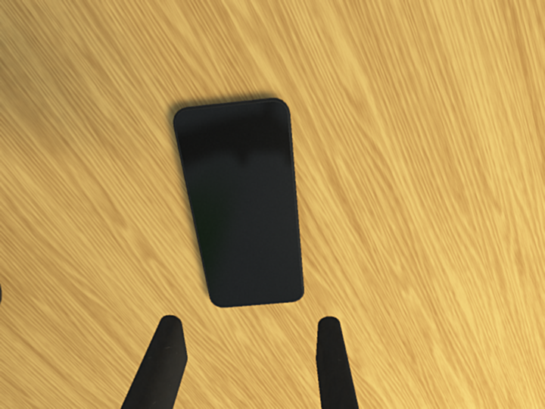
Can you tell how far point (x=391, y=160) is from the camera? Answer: 8.9in
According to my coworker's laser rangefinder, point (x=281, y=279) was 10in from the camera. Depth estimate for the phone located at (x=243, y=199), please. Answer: 9in
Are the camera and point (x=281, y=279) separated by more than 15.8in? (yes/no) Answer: no
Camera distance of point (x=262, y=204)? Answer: 9.1in
